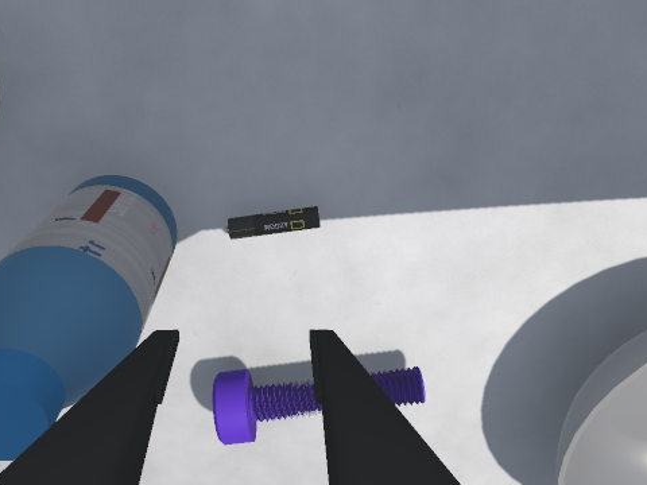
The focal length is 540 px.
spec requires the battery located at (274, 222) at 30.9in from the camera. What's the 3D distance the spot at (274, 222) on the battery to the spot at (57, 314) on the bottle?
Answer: Just about 4.5in.
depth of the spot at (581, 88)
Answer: About 9.8in.
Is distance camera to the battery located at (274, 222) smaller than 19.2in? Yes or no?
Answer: yes
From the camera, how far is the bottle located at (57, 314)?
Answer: I'd estimate 6.3in.
